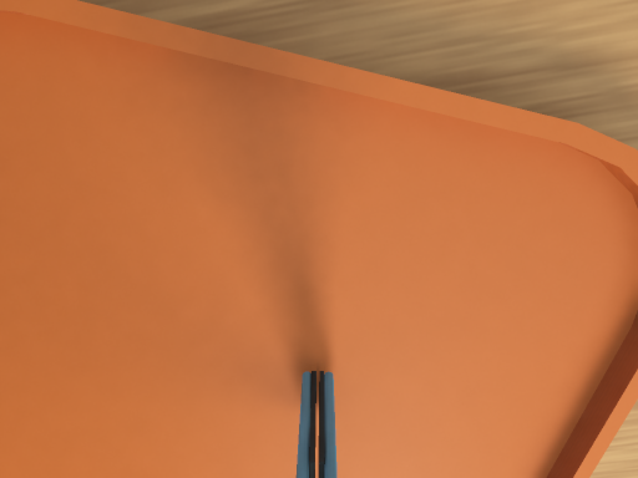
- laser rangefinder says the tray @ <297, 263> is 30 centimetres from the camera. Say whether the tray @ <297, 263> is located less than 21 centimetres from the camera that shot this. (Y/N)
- N.
